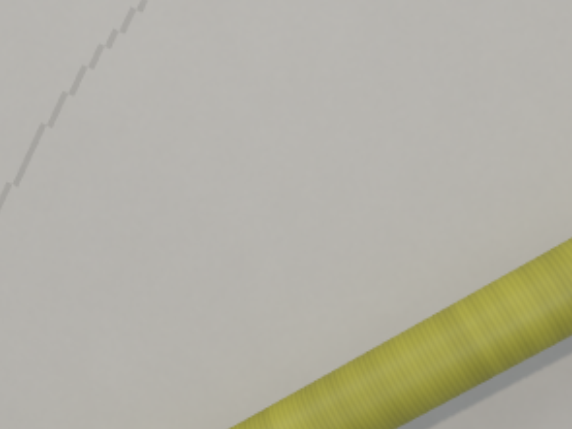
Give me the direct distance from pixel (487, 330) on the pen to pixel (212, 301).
28 millimetres

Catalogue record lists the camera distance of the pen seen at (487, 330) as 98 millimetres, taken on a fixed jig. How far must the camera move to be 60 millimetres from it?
38 millimetres

